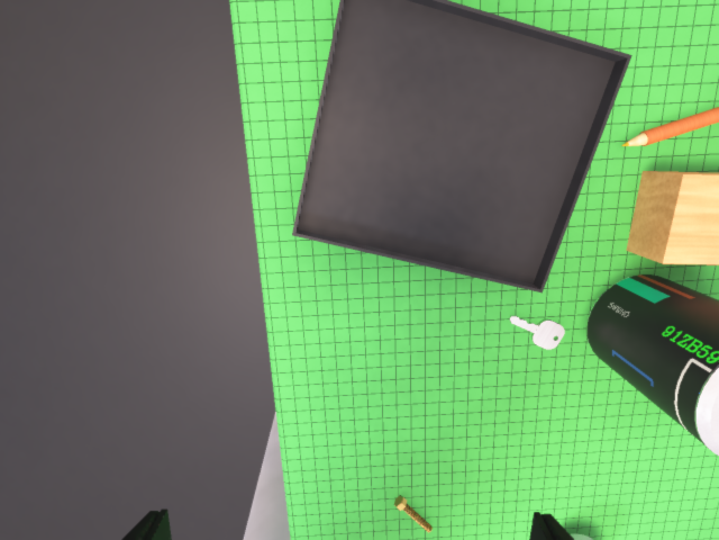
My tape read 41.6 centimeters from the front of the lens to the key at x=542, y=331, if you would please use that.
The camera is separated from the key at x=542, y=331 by 41.6 centimeters.
